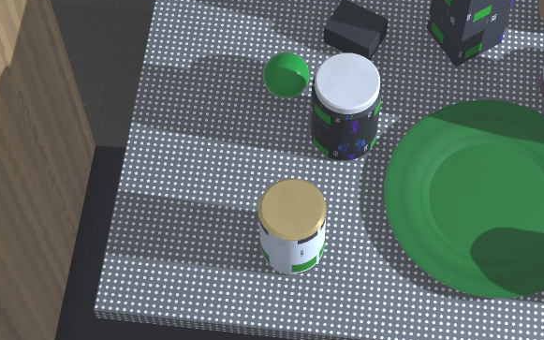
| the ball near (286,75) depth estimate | 1.48 metres. |
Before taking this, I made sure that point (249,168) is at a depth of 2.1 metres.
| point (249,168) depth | 2.1 metres. |
